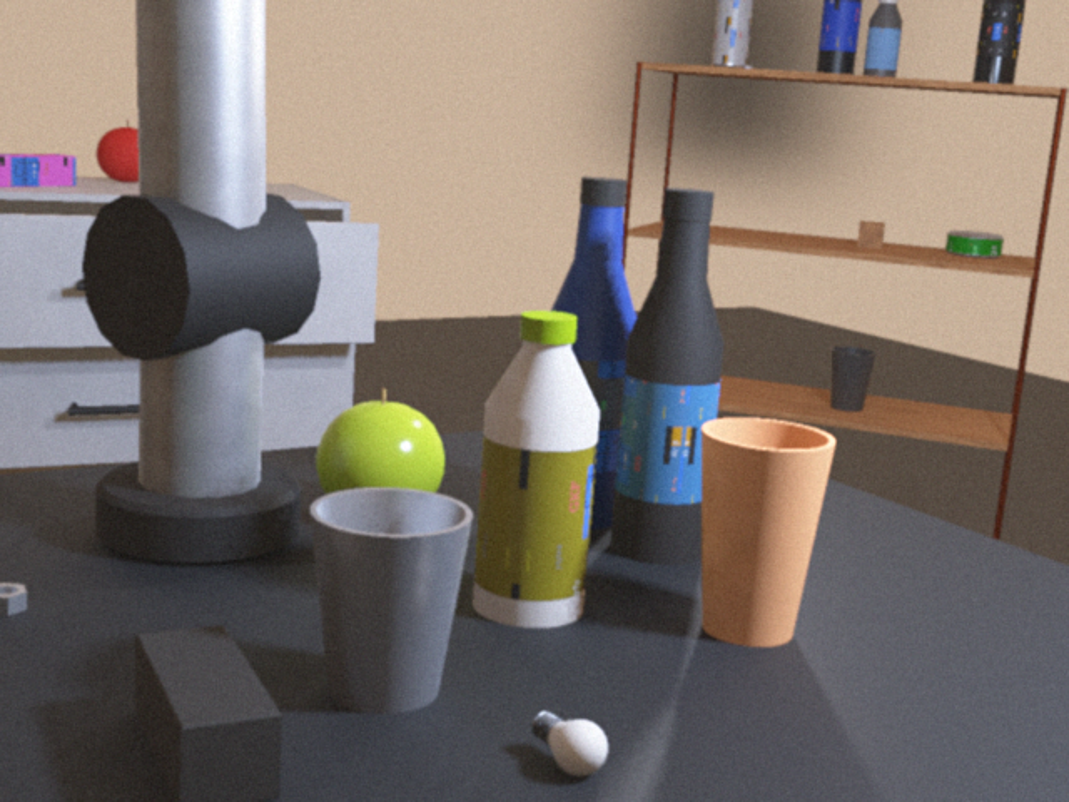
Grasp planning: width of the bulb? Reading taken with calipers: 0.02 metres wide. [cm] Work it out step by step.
Real span = 2.0 cm (as stated)
Answer: 2.0 cm
